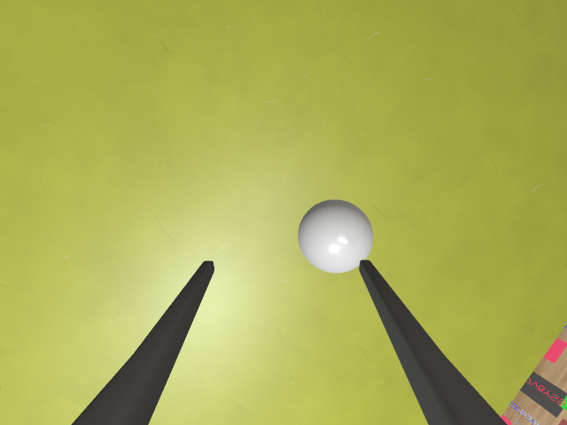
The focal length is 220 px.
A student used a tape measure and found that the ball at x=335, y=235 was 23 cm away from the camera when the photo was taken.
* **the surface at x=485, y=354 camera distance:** 37 cm
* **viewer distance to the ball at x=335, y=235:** 23 cm
